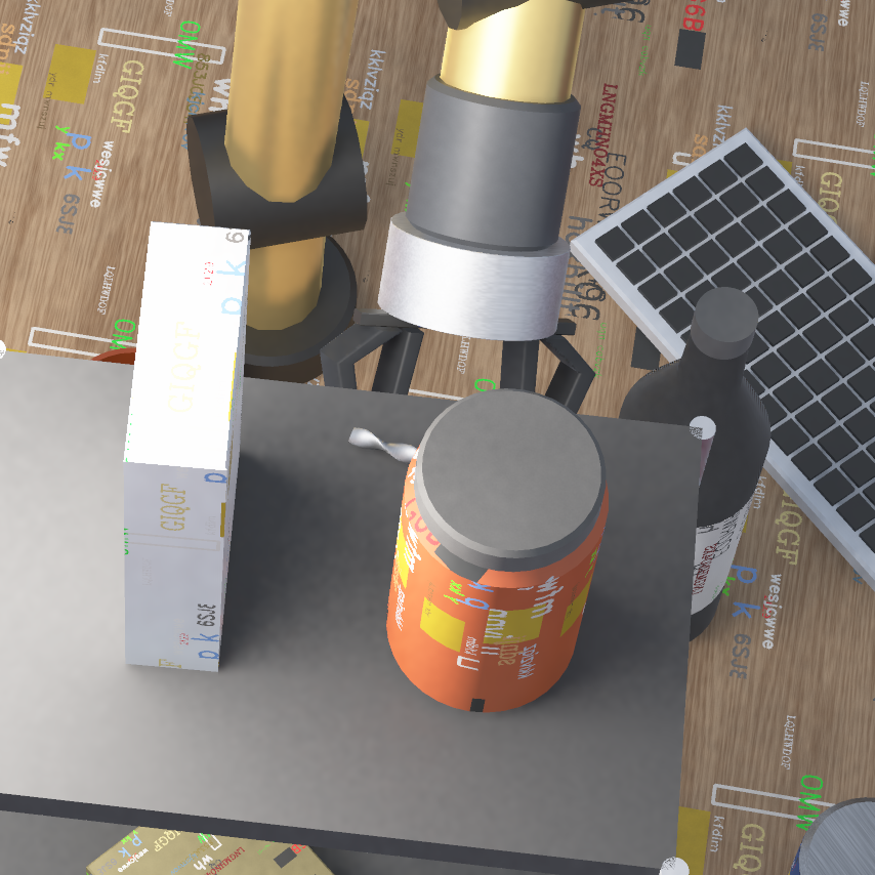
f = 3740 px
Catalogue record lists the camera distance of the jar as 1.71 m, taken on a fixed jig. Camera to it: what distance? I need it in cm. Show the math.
Depth = 171.0 cm, as given
Answer: 171.0 cm
